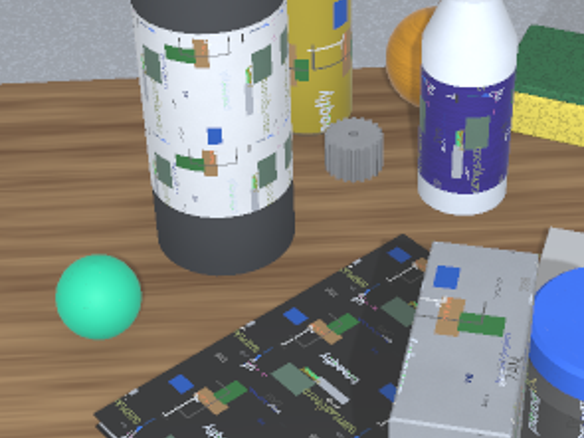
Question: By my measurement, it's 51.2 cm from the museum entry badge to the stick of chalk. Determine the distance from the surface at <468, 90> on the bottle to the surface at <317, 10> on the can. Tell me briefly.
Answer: Around 10.8 cm, point to point.

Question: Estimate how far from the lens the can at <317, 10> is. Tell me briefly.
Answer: The camera is 81.8 cm from the can at <317, 10>.

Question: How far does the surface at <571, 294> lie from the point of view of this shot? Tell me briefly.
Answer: About 55.9 cm from the camera.

